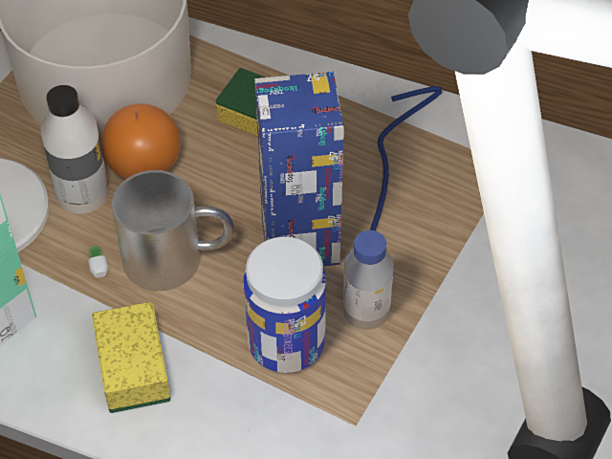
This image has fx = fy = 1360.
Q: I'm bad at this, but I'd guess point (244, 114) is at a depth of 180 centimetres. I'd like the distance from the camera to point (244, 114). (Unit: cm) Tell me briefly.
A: Roughly 144.8 centimetres from the viewpoint.
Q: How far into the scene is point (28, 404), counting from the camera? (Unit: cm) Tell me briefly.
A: Somewhere near 127.2 centimetres.
